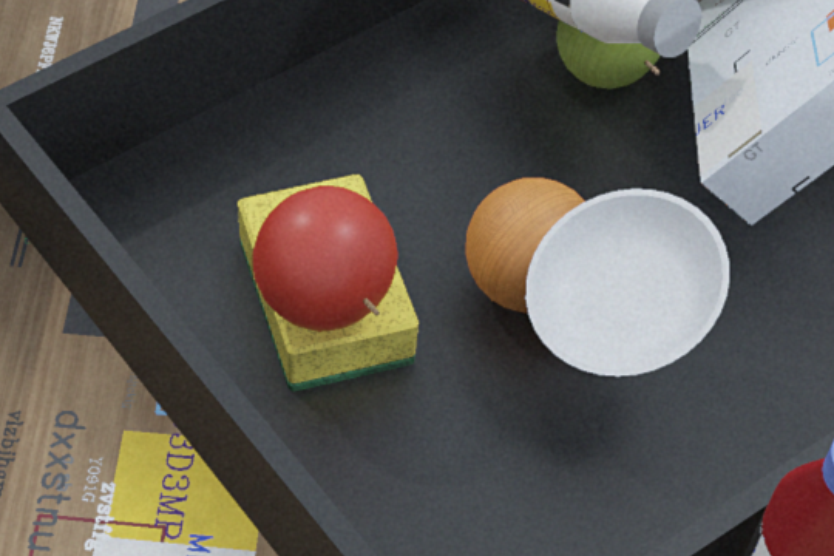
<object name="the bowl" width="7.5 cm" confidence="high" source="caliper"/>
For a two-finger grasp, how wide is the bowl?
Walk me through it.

Real span = 7.5 cm (your figure)
So the width is 7.5 cm.
